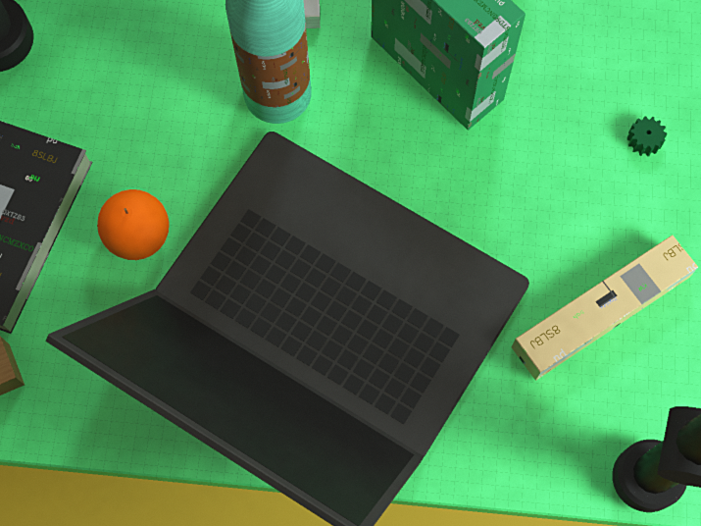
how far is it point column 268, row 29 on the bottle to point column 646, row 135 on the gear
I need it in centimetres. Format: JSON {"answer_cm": 43.5}
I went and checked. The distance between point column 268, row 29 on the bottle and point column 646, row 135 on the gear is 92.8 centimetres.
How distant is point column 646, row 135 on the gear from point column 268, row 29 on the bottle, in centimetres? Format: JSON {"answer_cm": 92.8}
